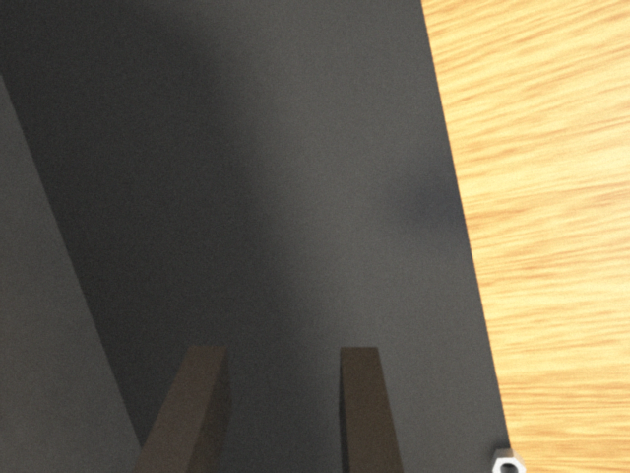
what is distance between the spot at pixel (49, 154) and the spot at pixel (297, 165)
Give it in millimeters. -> 200 millimetres.
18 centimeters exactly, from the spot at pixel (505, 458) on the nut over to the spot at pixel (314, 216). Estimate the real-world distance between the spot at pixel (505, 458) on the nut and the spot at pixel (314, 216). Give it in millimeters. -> 180 millimetres.
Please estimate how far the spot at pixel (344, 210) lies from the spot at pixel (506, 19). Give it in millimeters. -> 127 millimetres.
